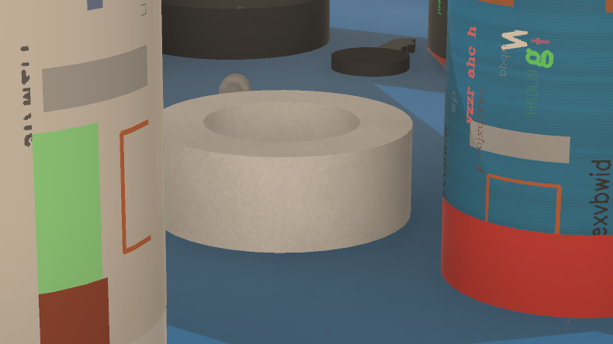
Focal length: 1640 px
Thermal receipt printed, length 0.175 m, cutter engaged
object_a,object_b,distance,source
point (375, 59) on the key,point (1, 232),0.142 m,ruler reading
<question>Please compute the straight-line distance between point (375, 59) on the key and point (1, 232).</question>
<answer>0.142 m</answer>
